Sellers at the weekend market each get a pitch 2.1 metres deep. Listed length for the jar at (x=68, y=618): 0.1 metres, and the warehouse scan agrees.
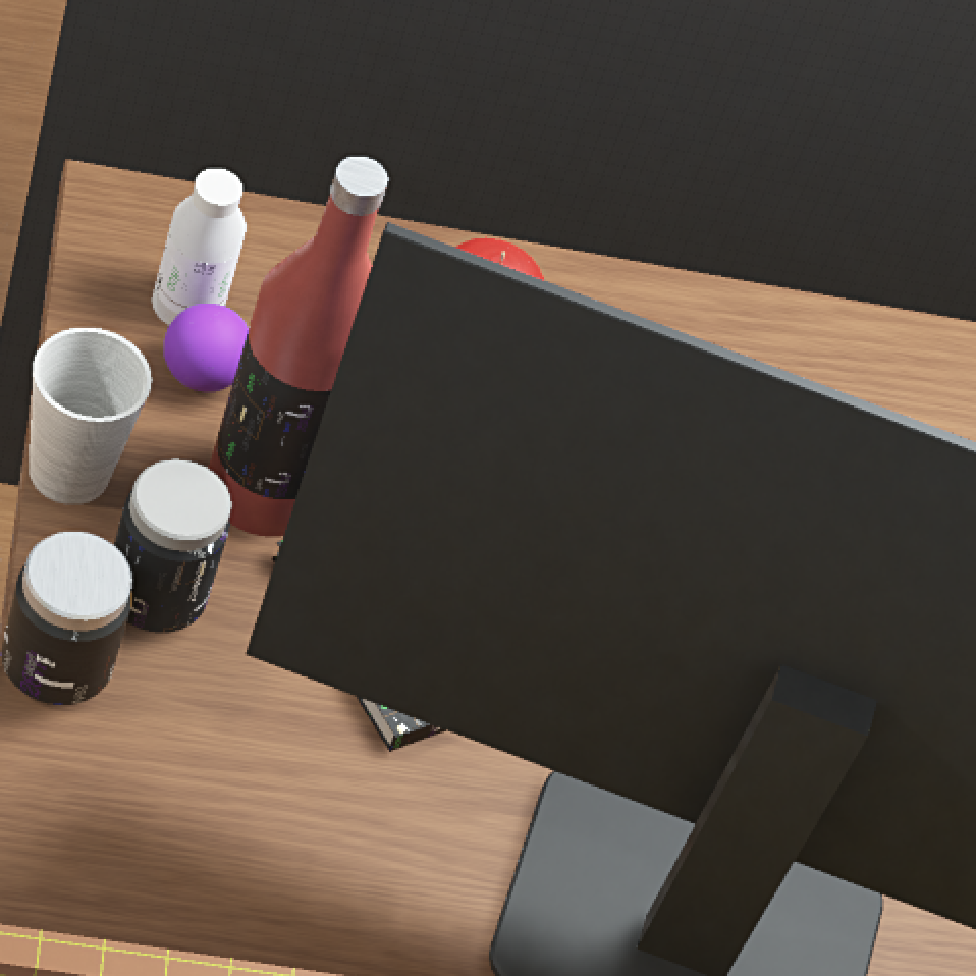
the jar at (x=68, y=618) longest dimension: 0.1 metres
